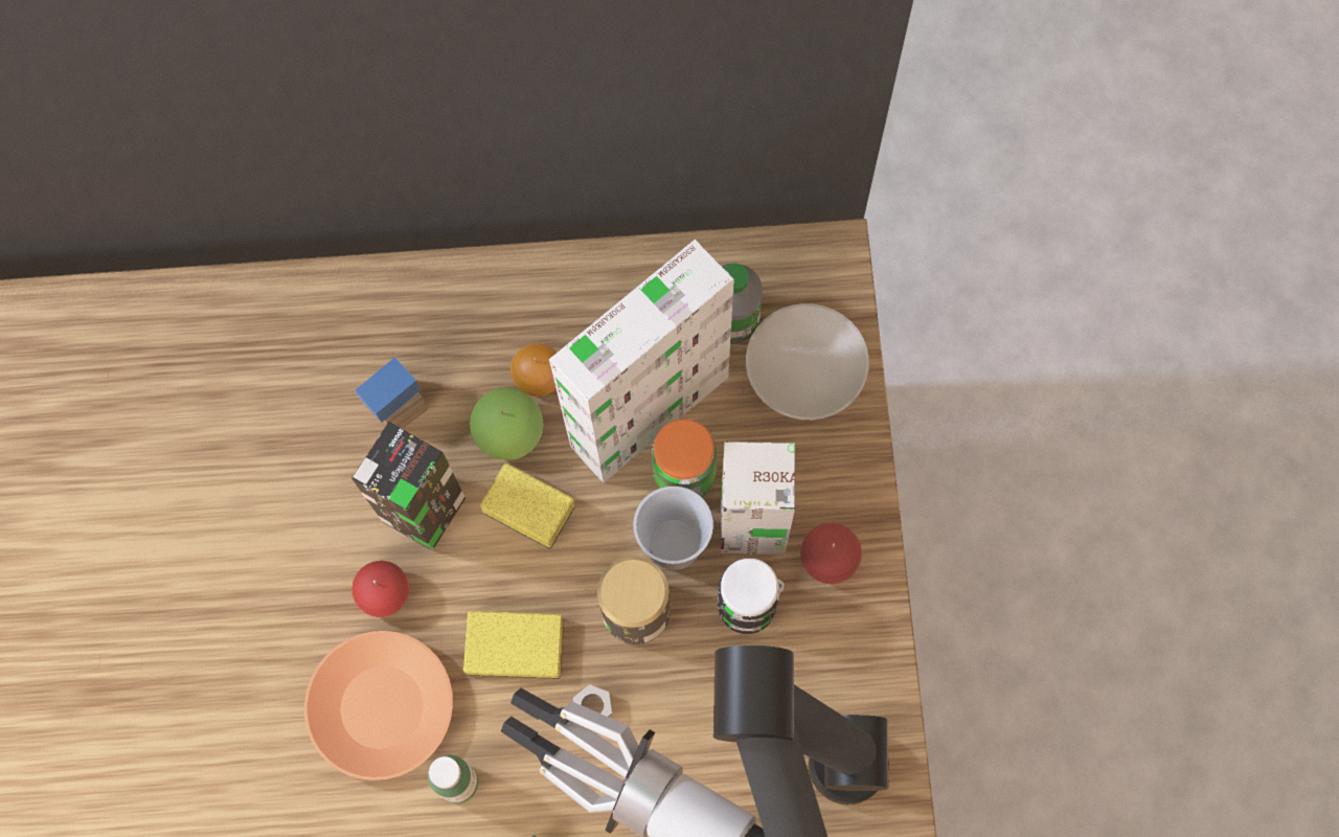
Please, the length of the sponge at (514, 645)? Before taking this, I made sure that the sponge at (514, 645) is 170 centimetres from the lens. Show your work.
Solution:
Distance from the camera ≈ 170.0 cm (your figure)
Edges: (465, 643), (561, 646)
Size in the image = sqrt((561 - 465)^2 + (646 - 643)^2) = 96 px
Focal length ≈ 1730 px
Real size = distance from the camera * size in the image / focal length = 170.0 * 96 / 1730 = 9.4 cm
